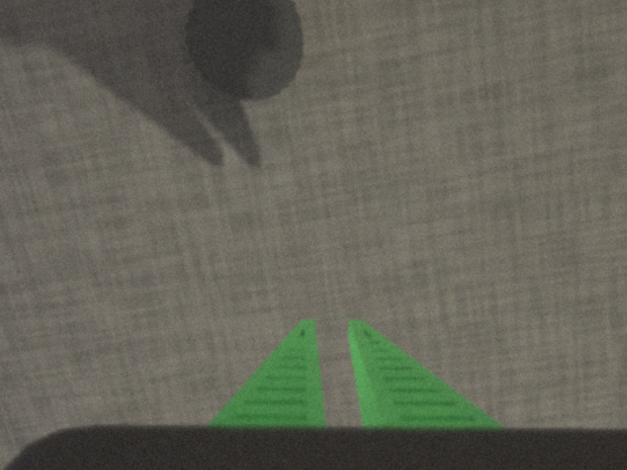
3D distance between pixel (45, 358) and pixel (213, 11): 17.3 cm
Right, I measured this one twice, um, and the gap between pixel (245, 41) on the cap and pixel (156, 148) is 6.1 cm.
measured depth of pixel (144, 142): 19 cm
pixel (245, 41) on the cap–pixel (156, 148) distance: 6.1 cm
